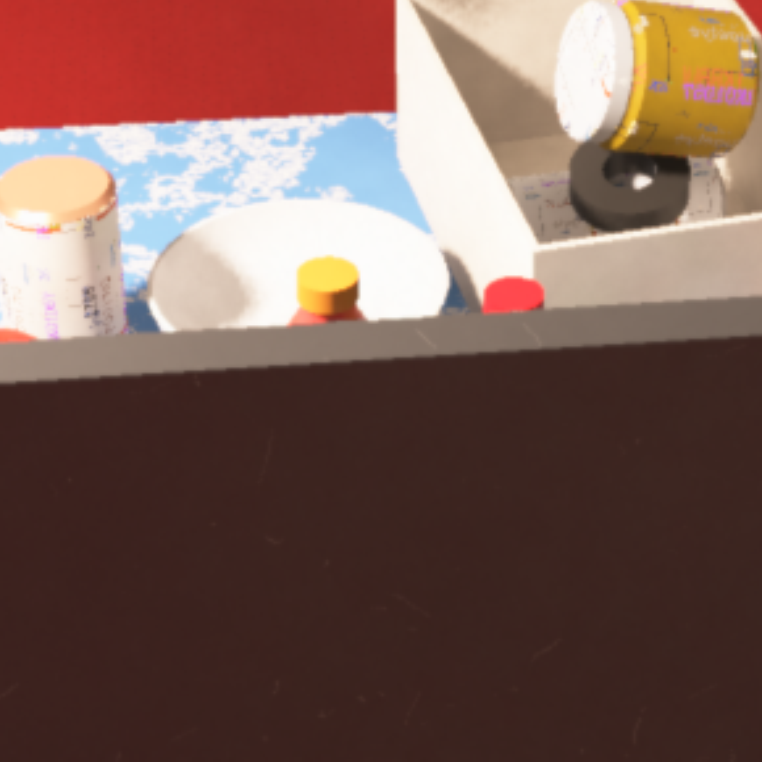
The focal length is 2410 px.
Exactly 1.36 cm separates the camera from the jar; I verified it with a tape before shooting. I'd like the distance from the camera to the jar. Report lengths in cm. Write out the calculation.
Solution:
1.36 cm can't be right, so I'll go by the picture.
Physical span ≈ 8.3 cm
Endpoints: (651, 150), (664, 4)
Span in pixels = √((664 - 651)² + (150 - 4)²) = 147 px
Depth = focal length · physical span / span in pixels = 2410 · 8.3 / 147 = 136.1 cm
